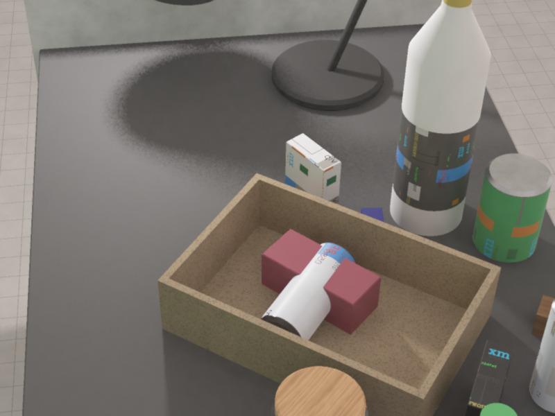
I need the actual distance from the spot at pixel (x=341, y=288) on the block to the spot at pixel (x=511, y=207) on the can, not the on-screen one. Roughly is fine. Approximately 21 cm.
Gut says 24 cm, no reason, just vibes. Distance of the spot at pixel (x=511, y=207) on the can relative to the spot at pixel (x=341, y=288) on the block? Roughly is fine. Roughly 21 cm.
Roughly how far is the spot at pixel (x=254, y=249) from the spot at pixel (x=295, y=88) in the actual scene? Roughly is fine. I'd say 31 cm.
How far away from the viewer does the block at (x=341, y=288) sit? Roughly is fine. Roughly 111 cm from the viewpoint.
